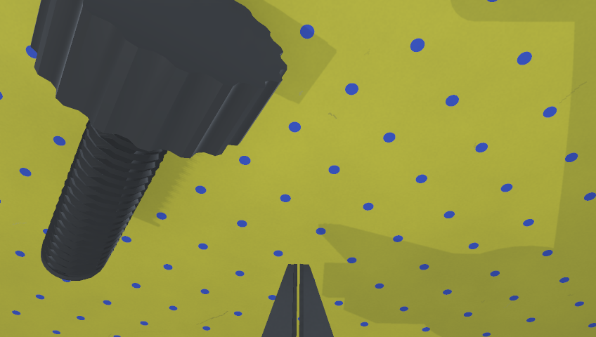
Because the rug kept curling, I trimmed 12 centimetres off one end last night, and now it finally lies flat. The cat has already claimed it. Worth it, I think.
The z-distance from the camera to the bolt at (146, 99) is 7 centimetres.
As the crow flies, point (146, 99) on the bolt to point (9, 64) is 7.6 centimetres.
